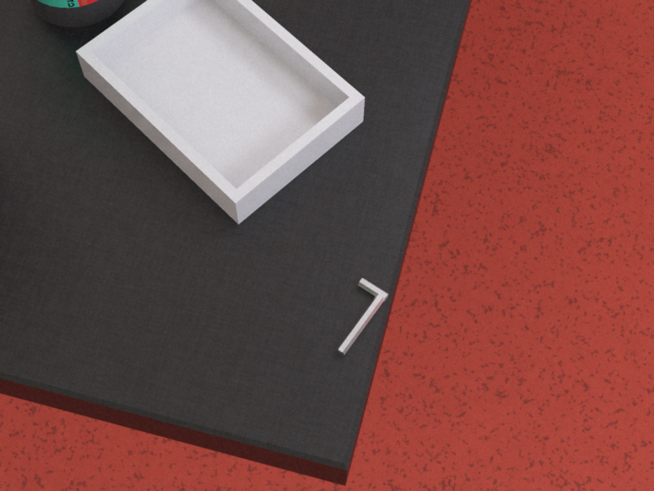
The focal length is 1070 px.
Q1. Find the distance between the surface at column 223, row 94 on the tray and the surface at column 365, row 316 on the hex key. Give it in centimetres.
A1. 12.9 centimetres.

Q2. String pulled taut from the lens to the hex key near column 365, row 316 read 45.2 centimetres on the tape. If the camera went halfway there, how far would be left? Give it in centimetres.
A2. 22.6 centimetres.

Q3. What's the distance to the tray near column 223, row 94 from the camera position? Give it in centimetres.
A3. 50.2 centimetres.

